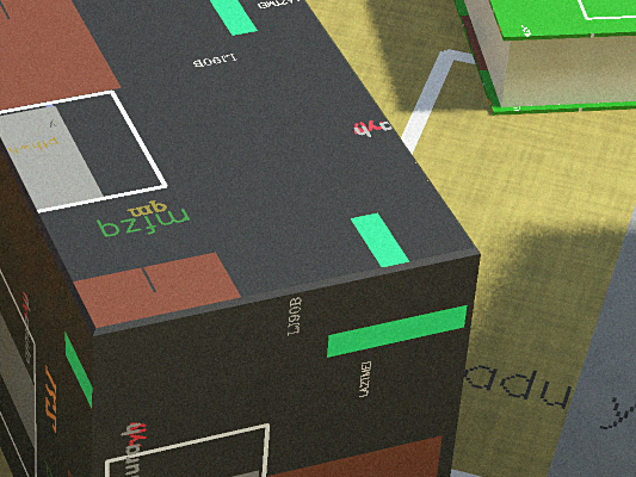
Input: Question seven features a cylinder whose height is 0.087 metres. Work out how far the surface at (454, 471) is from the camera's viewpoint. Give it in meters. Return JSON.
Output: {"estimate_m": 0.468}
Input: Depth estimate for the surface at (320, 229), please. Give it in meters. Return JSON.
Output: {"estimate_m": 0.403}
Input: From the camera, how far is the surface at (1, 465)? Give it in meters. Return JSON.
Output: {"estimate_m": 0.461}
